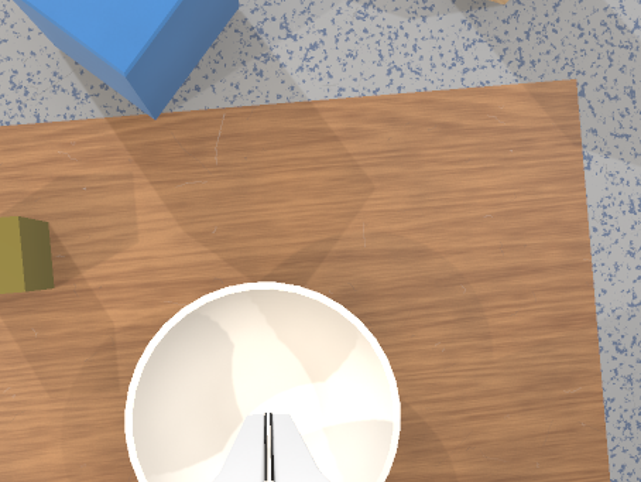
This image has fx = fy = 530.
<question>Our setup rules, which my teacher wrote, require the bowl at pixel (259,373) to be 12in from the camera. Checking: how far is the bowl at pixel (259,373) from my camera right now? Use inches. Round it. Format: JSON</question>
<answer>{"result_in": 10}</answer>
